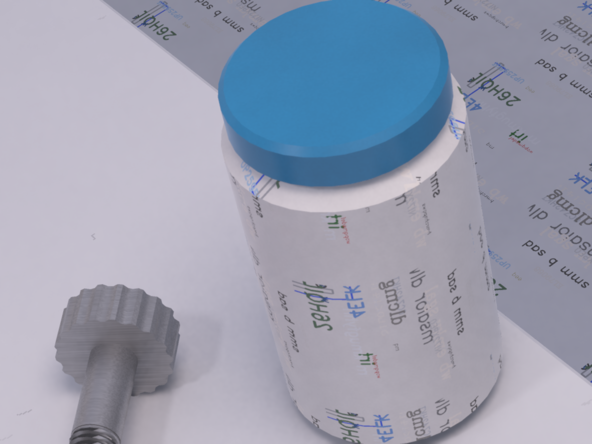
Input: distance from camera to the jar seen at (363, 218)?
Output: about 53.6 centimetres
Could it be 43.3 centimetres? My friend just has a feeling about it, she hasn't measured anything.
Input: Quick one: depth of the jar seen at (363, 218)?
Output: about 53.6 centimetres
